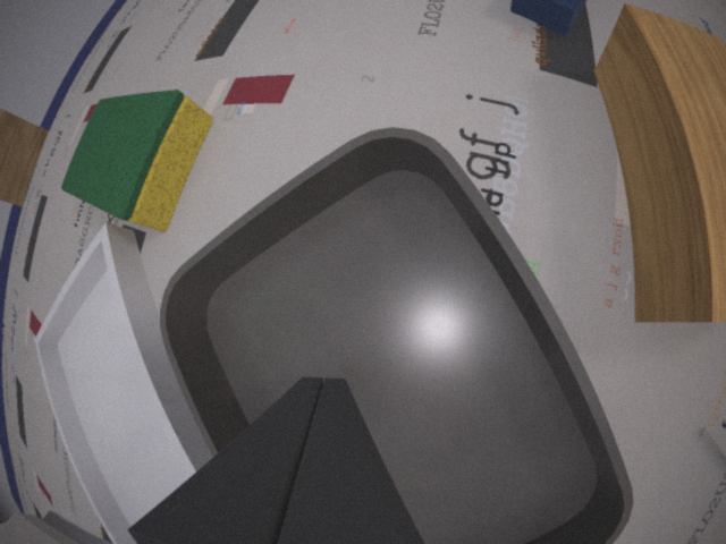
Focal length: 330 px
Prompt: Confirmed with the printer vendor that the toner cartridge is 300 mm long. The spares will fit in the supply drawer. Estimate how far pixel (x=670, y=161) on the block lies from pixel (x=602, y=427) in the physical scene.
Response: It comes to 86 mm.

